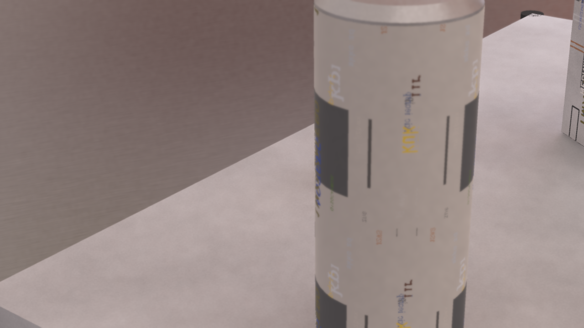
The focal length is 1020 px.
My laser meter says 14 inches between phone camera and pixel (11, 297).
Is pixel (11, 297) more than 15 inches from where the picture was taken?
no

